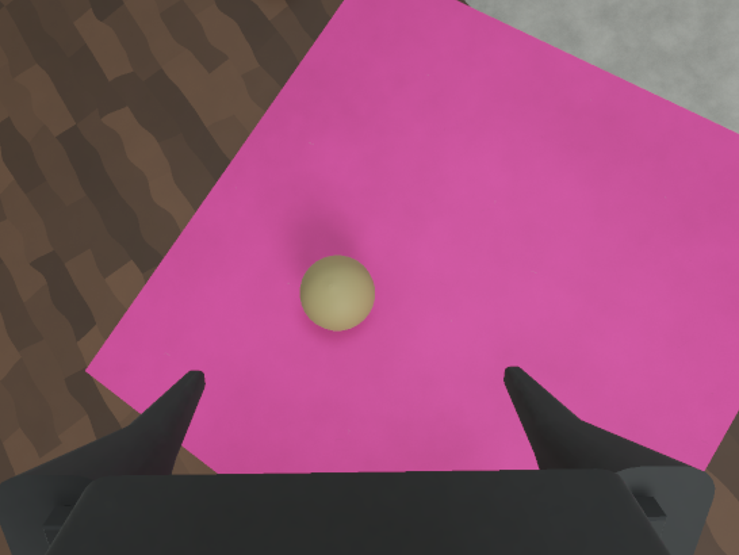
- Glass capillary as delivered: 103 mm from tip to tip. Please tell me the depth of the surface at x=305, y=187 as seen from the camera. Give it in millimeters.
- around 331 mm
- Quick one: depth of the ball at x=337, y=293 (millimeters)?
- around 272 mm
